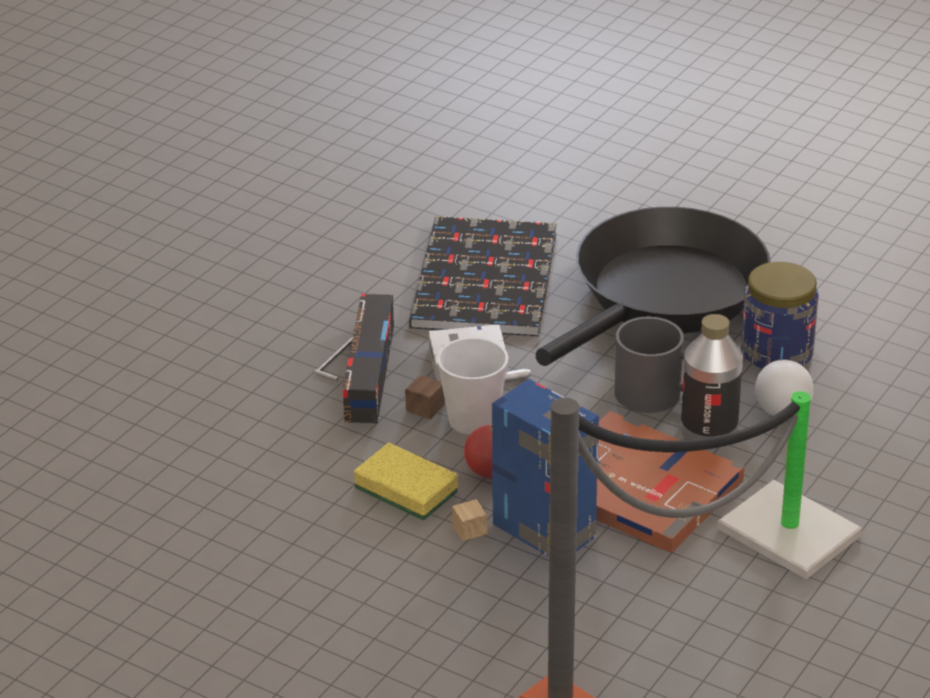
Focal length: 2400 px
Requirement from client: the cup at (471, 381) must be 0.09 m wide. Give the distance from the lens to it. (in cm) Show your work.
Actual size ≈ 7.1 cm
Endpoints: (443, 390), (504, 378)
Apparent size = √((504 - 443)² + (390 - 378)²) = 62 px
Distance from the camera = focal length · actual size / apparent size = 2400 · 7.1 / 62 = 274.8 cm
